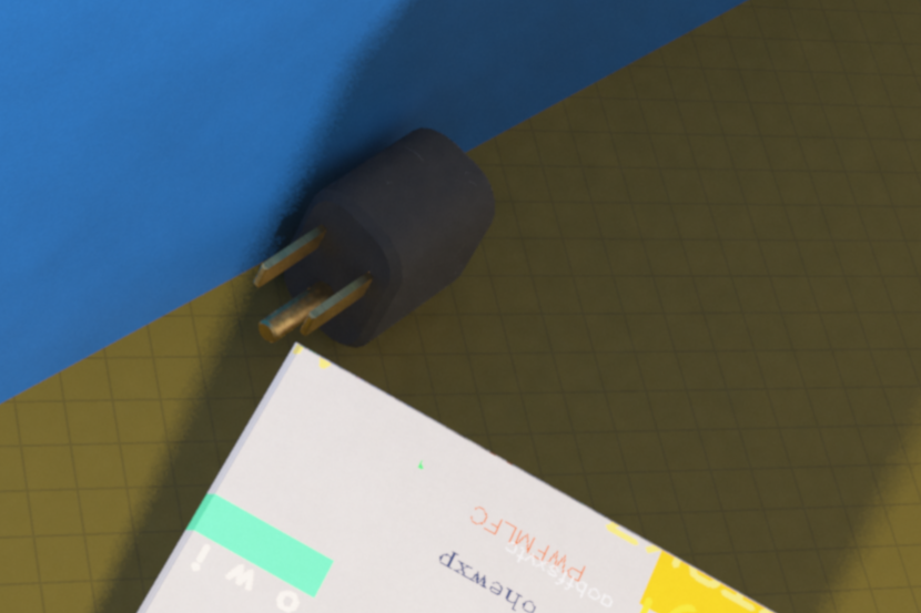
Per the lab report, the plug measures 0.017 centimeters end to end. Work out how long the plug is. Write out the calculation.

0.017 centimeters can't be right, so I'll go by the picture.
Depth ≈ 50.1 cm
Endpoints: (259, 328), (480, 169)
Size in pixels = √((480 - 259)² + (328 - 169)²) = 272 px
Focal length ≈ 2680 px
Physical size = depth × size in pixels / focal length = 50.1 × 272 / 2680 = 5.1 cm
